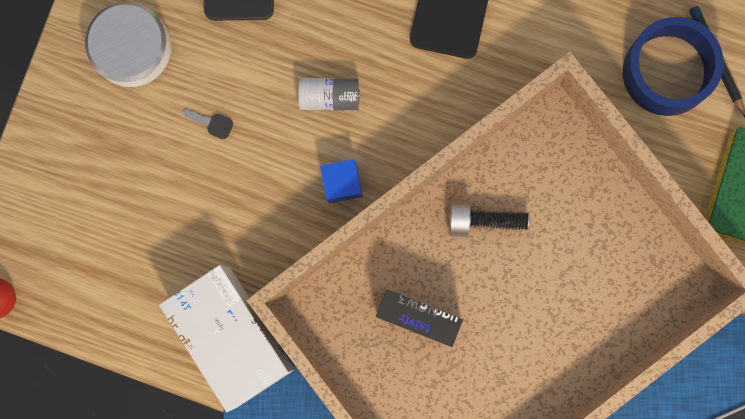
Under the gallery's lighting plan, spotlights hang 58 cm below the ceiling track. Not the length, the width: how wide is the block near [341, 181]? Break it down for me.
Distance ≈ 122.0 cm
Endpoints: (323, 184), (359, 177)
Size in the image = √((359 − 323)² + (184 − 177)²) = 37 px
Focal length ≈ 1200 px
True size = distance × size in the image / focal length = 122.0 × 37 / 1200 = 3.8 cm
